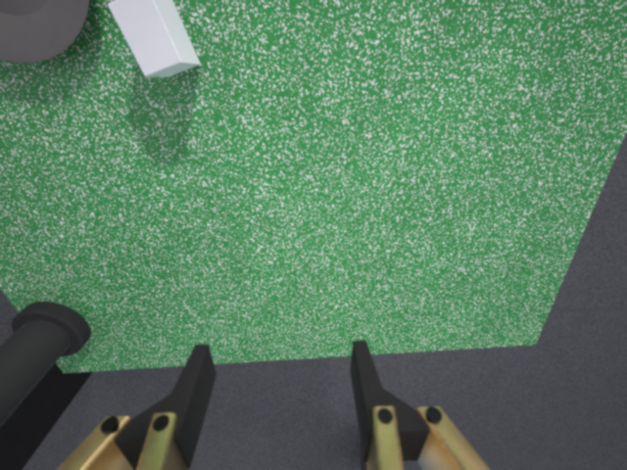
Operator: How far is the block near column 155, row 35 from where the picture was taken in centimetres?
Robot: In camera coordinates, the block near column 155, row 35 has a depth of 21.9 cm.
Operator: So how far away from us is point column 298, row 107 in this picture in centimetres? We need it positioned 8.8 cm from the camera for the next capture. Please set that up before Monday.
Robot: The depth of point column 298, row 107 is 28.7 cm.
